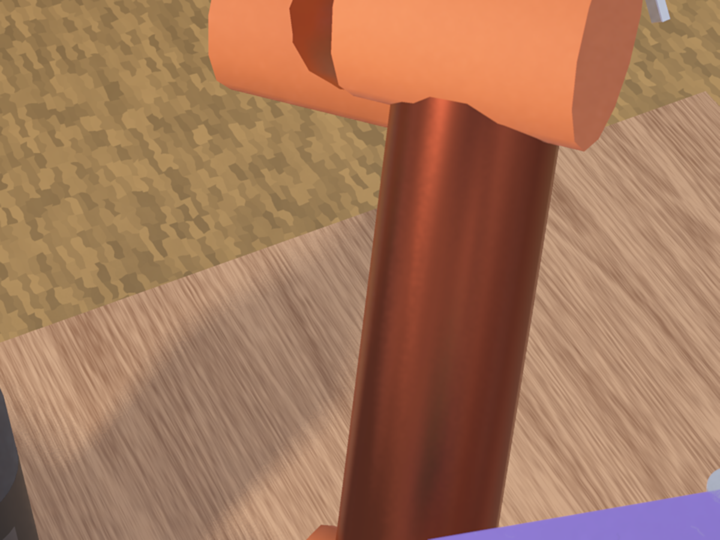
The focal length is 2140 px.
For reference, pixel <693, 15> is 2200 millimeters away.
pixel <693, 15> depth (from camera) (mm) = 2200
